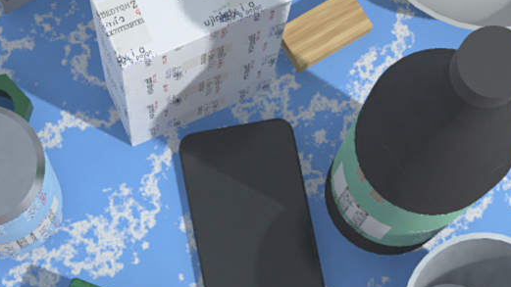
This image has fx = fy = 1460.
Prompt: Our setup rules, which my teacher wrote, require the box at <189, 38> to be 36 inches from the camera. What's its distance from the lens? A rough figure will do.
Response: Estimated at 28 inches.

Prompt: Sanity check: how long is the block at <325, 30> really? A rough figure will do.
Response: It comes to about 2 inches.

